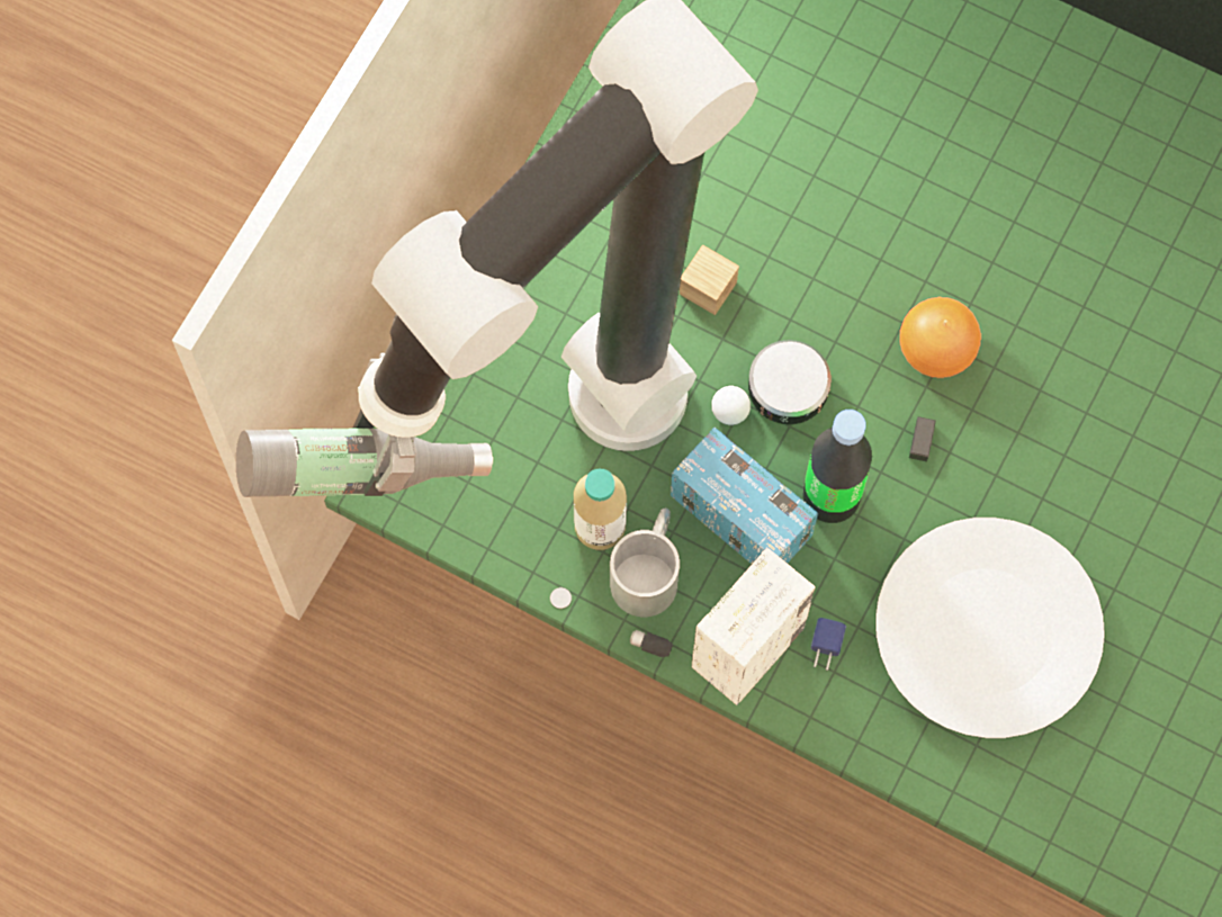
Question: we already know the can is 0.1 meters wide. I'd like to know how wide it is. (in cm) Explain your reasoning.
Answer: True size = 10.0 cm (from the question)
Answer: 10.0 cm
